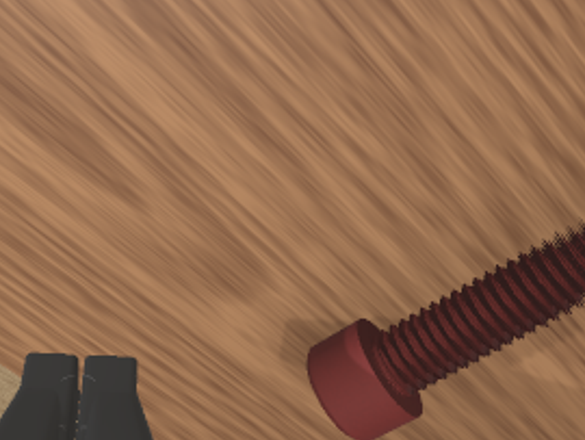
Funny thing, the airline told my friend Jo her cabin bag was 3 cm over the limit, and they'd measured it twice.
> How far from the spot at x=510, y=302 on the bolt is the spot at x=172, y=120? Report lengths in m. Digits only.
0.077
